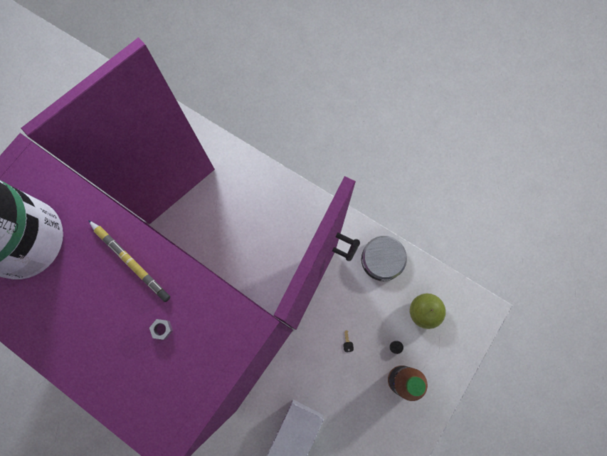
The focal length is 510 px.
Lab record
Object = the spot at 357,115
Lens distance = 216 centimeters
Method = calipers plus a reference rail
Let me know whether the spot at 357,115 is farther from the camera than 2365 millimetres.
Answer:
No.
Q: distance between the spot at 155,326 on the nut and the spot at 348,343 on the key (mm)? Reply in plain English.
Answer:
The distance from the spot at 155,326 on the nut to the spot at 348,343 on the key is 543 millimetres.
